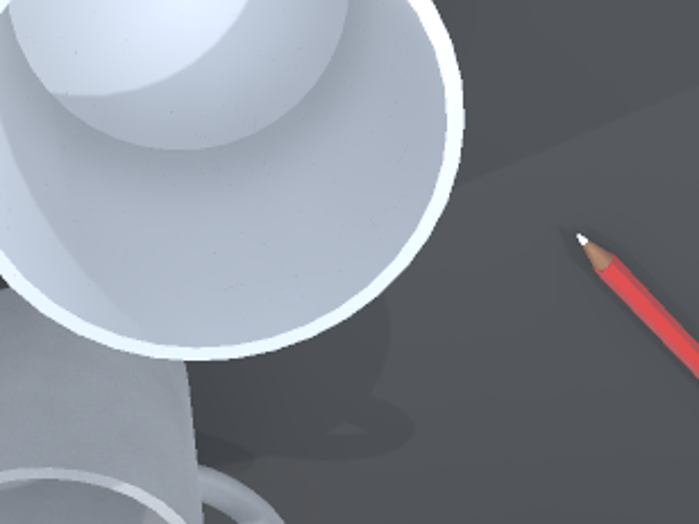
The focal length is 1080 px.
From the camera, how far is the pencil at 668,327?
331 mm
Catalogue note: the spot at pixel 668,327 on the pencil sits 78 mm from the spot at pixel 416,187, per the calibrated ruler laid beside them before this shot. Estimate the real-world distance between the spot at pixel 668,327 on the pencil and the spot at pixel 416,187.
78 mm
